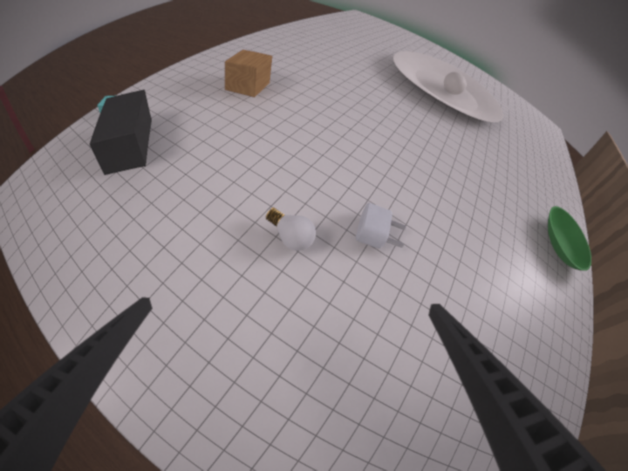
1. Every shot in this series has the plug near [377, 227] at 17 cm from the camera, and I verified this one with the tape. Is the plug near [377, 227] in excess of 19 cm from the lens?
No.
